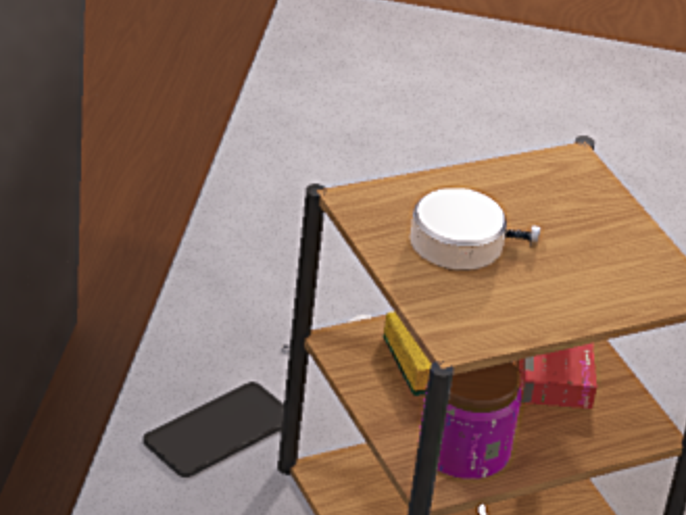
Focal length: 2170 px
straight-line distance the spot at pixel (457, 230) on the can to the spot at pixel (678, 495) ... 1.2 ft.
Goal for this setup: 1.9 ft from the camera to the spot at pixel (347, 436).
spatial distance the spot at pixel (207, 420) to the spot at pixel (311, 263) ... 0.9 ft.
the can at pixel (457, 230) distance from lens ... 6.3 ft.
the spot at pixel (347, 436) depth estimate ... 7.5 ft.
